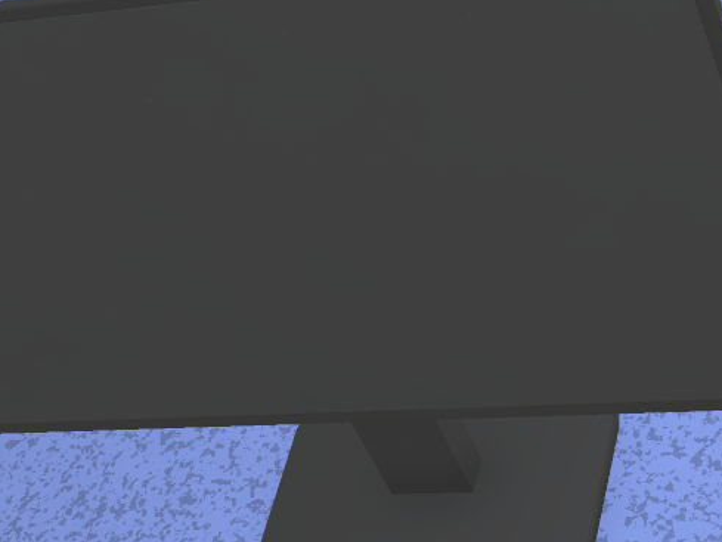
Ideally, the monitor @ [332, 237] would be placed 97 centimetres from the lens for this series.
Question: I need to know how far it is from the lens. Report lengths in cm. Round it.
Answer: The monitor @ [332, 237] sits about 122 centimetres away.

